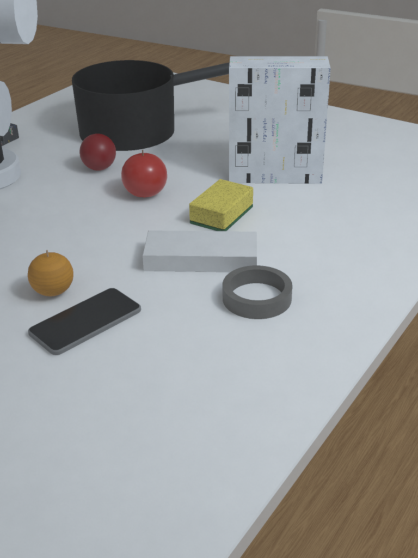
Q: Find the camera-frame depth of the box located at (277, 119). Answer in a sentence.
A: The depth is 1308 millimeters.
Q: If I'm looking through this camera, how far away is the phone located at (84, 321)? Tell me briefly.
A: Somewhere near 1031 millimeters.
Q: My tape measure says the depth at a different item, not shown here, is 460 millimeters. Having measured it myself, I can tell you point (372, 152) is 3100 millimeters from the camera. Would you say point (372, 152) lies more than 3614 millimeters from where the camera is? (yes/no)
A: No.
